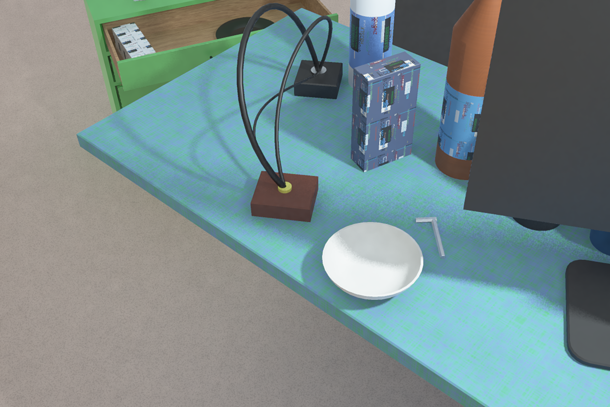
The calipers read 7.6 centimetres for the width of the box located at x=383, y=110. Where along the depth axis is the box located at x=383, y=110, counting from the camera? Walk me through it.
Physical size ~ 7.6 cm (as stated)
Endpoints: (352, 110), (415, 112)
Size in pixels = sqrt((415 - 352)**2 + (112 - 110)**2) = 63 px
Focal length ~ 700 px
Distance from the camera = focal length * physical size / size in pixels = 700 * 7.6 / 63 = 84.4 cm
